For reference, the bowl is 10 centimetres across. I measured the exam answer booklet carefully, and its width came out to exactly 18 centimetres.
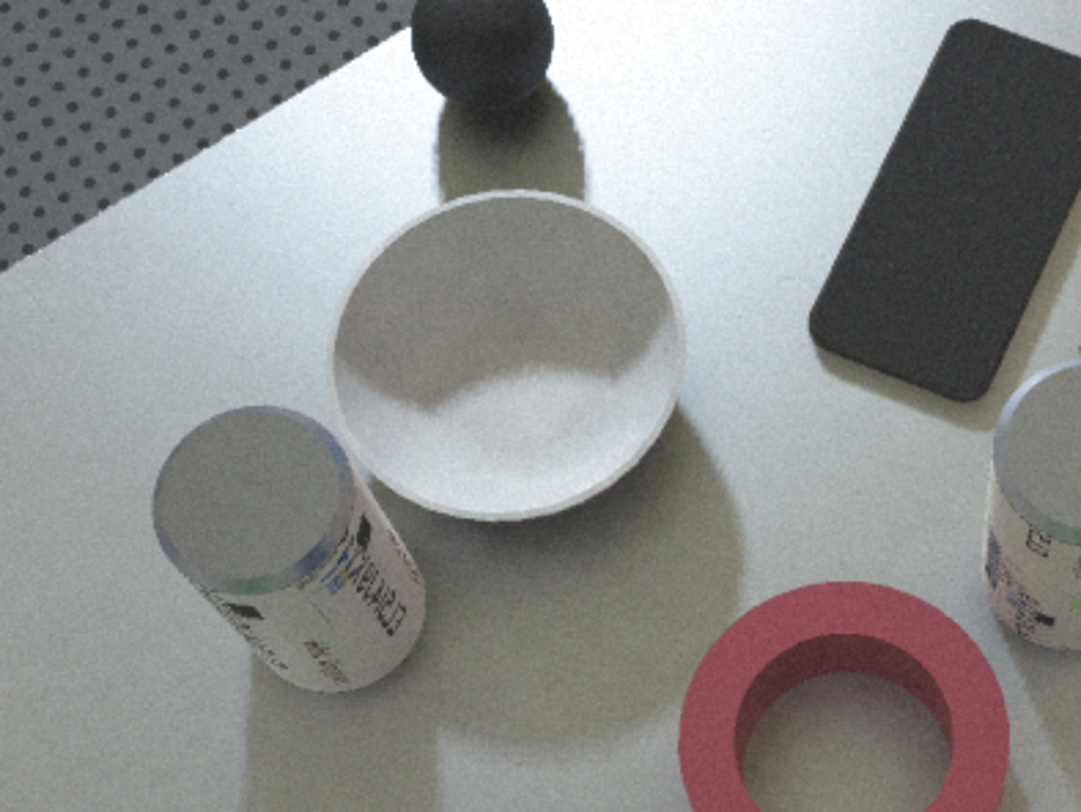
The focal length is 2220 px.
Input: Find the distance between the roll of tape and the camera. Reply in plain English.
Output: 59 centimetres from the camera.
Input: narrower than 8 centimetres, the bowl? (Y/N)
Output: N
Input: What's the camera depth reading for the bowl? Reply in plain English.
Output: 64 centimetres from the camera.
